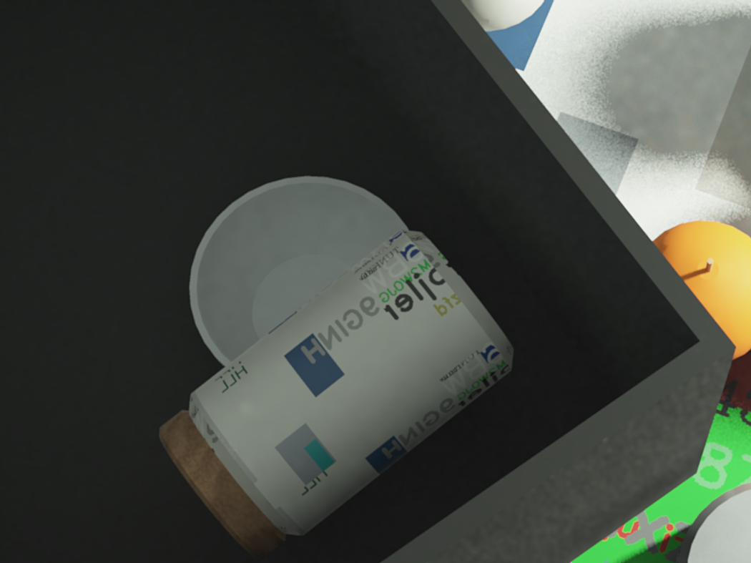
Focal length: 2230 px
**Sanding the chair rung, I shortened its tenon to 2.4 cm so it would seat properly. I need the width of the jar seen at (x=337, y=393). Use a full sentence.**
The width of the jar seen at (x=337, y=393) is 7.1 cm.

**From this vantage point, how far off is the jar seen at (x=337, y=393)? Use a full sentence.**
The range from the camera to the jar seen at (x=337, y=393) is 86.7 cm.

